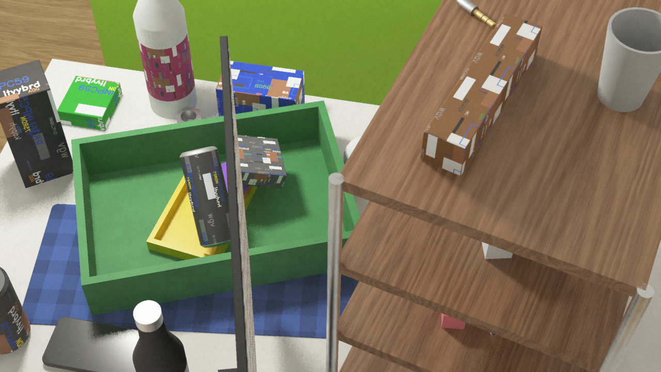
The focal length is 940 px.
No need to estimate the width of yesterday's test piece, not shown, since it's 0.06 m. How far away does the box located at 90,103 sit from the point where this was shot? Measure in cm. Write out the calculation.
Real span ≈ 8.3 cm
Edges: (63, 98), (116, 107)
Span in pixels = √((116 − 63)² + (107 − 98)²) = 54 px
Distance = focal length × real span / span in pixels = 940 × 8.3 / 54 = 144.5 cm
